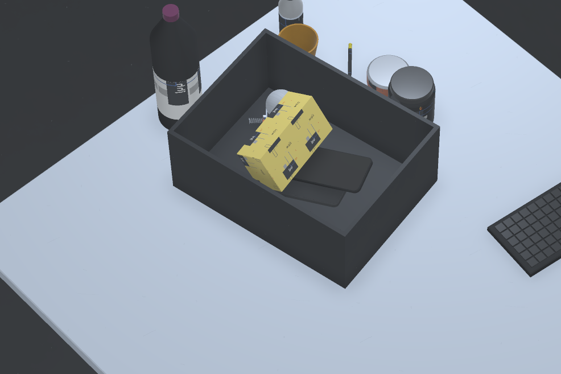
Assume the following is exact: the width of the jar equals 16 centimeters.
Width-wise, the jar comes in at 16 centimeters.
